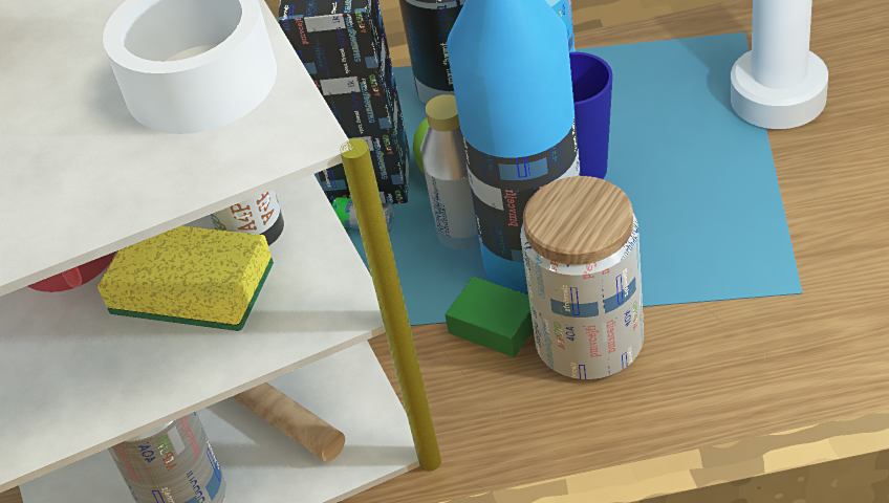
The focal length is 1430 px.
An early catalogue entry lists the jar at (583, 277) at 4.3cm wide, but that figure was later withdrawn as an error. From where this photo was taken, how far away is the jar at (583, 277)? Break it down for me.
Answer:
Real size ≈ 8.3 cm
Edges: (528, 285), (640, 269)
Size in the image = sqrt((640 - 528)^2 + (285 - 269)^2) = 113 px
Distance from the camera = focal length * real size / size in the image = 1430 * 8.3 / 113 = 105.0 cm
